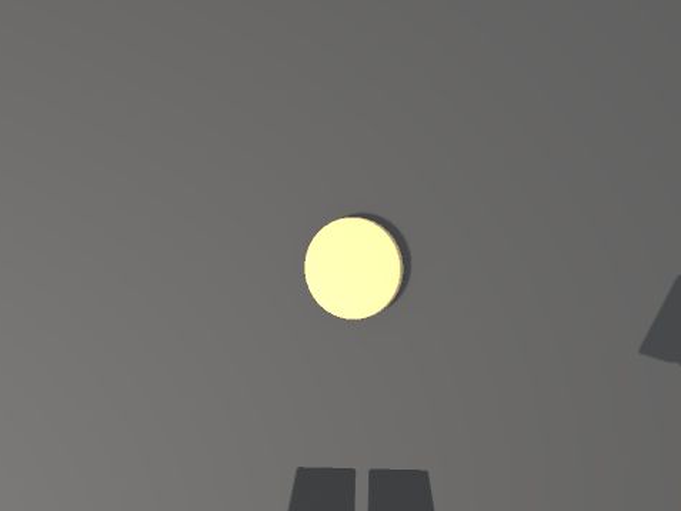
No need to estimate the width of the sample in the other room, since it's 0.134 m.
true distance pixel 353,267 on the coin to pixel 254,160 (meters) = 0.032
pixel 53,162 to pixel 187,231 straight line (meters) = 0.039
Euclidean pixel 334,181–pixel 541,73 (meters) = 0.046
